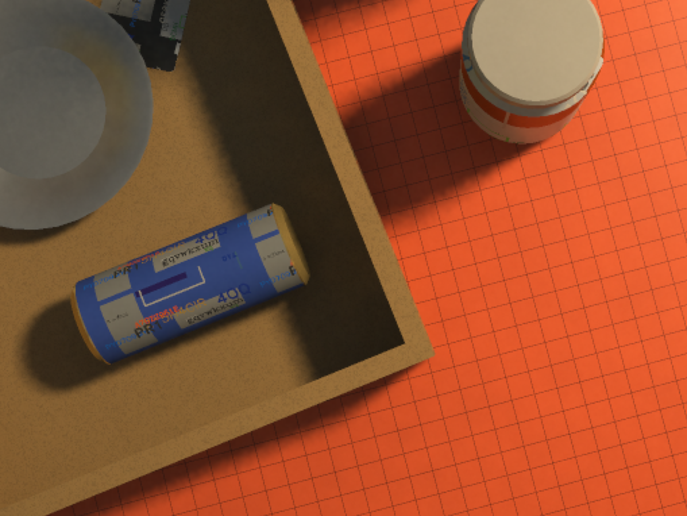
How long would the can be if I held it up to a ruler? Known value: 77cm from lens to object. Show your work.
Distance ≈ 77.0 cm (as stated)
Endpoints: (78, 329), (297, 240)
Apparent span = √((297 − 78)² + (329 − 240)²) = 236 px
Focal length ≈ 1310 px
Actual span = distance × apparent span / focal length = 77.0 × 236 / 1310 = 13.9 cm
